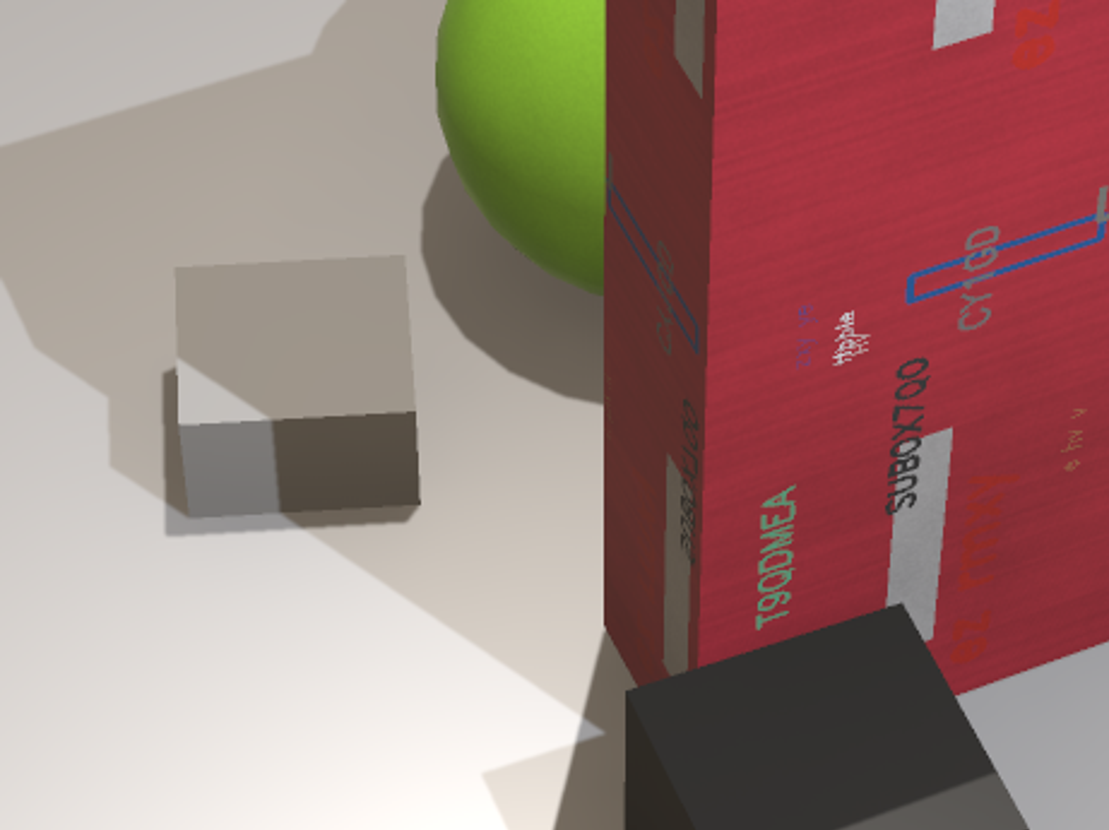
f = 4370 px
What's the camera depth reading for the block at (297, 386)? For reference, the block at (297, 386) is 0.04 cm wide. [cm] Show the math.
0.04 cm can't be right, so I'll go by the picture.
Actual size ≈ 3.6 cm
Edge pixels: (179, 393), (412, 379)
Size in pixels = √((412 − 179)² + (393 − 379)²) = 233 px
Depth = focal length × actual size / size in pixels = 4370 × 3.6 / 233 = 67.5 cm
